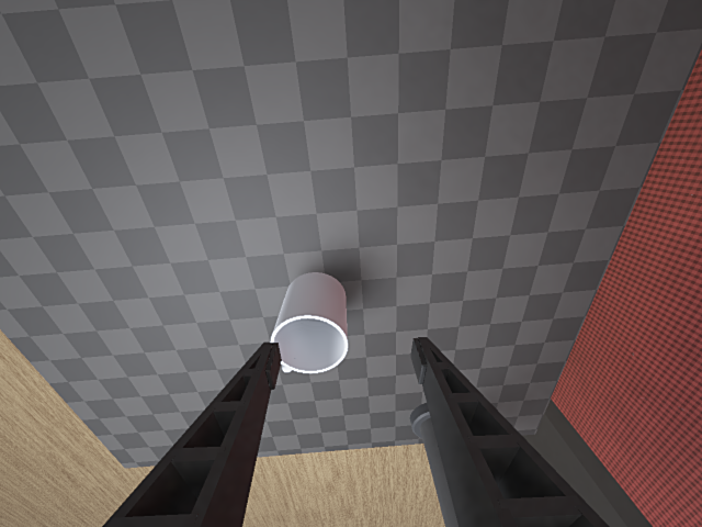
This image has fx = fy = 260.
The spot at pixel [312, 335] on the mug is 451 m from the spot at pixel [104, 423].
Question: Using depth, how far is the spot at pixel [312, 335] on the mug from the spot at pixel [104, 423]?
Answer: That 451 m doesn't fit this picture. I'd estimate 451 millimeters.

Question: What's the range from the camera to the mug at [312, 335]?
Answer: 345 millimeters

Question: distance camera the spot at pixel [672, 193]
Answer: 350 millimeters

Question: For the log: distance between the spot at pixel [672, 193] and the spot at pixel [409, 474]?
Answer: 2487 millimeters

